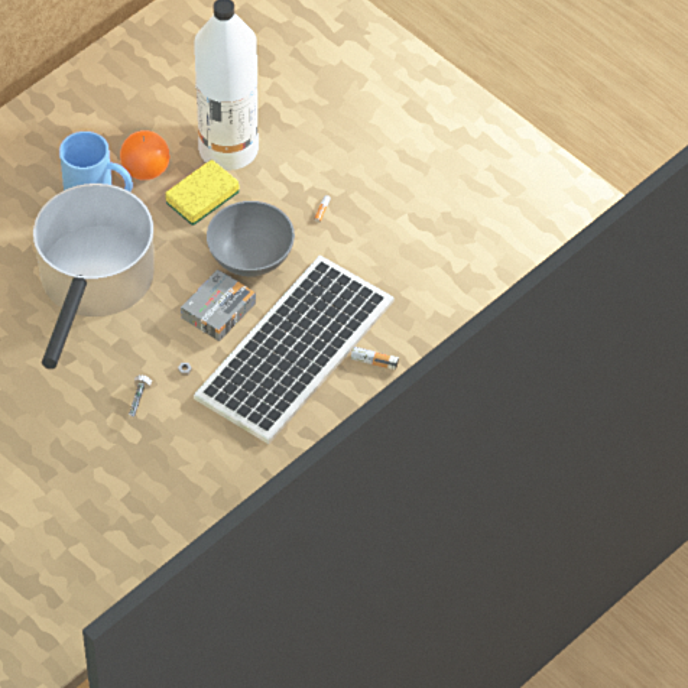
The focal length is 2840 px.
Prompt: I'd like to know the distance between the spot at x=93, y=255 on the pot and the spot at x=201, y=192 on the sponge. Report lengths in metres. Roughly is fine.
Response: 0.2 m

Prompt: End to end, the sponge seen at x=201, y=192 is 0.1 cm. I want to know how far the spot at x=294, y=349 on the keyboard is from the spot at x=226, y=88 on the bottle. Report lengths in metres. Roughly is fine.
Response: 0.4 m

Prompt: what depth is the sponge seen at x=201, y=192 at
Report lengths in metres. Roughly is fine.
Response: 4.1 m

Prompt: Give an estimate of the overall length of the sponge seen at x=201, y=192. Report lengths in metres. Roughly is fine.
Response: It looks closer to 0.1 m, so I'd double-check that 0.1 cm.

